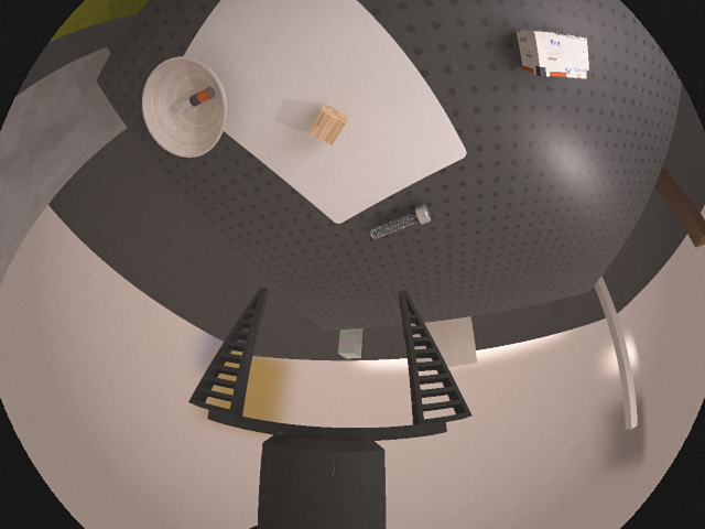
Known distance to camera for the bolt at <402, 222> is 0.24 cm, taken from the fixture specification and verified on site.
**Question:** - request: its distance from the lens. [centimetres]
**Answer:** I think there's been a mix-up: it looks like 38.6 cm, not 0.24 cm.

